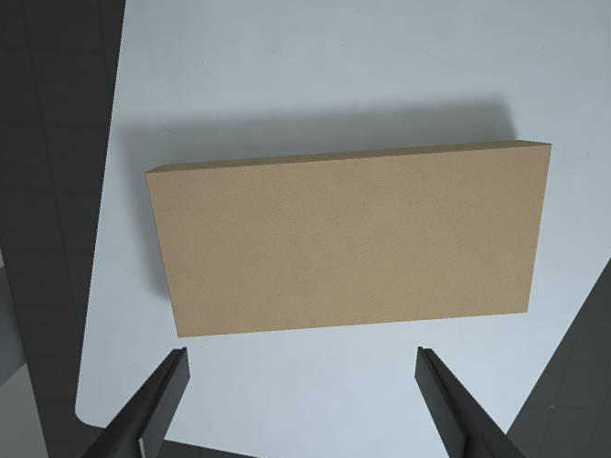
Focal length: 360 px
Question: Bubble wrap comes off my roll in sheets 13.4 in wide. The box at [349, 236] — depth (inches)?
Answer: 9.5 in

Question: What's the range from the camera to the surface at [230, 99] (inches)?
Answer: 9.7 in

